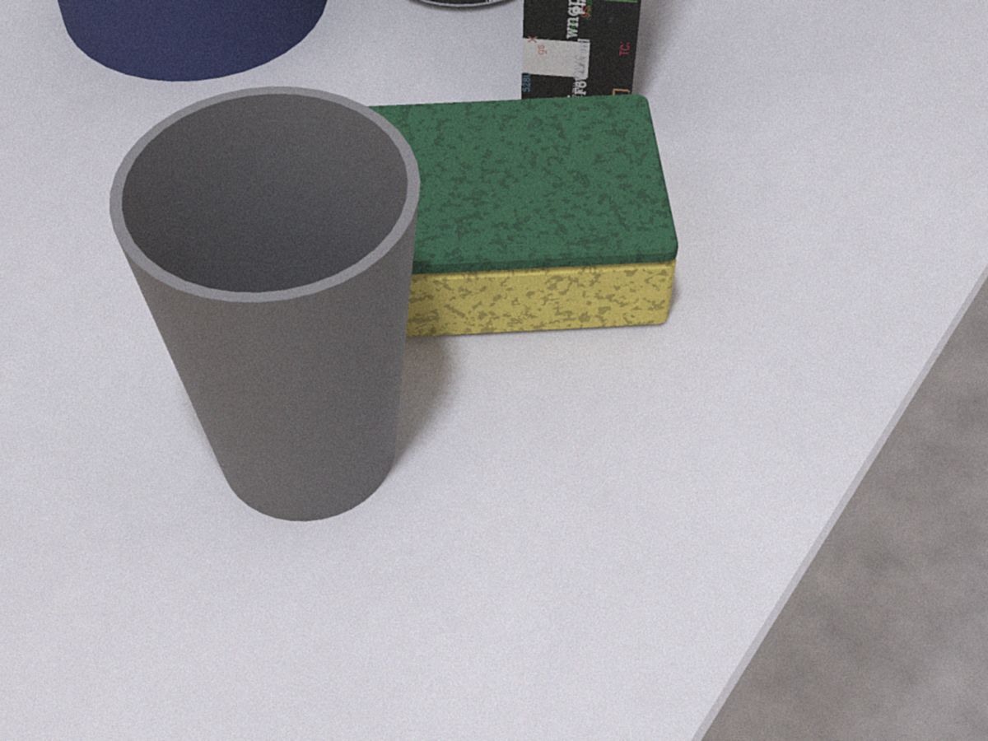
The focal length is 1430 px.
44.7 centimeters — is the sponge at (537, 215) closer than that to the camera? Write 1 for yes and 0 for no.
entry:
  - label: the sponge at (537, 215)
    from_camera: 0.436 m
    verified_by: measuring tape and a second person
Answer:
1
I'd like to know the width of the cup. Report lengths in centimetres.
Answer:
6.7 centimeters wide.
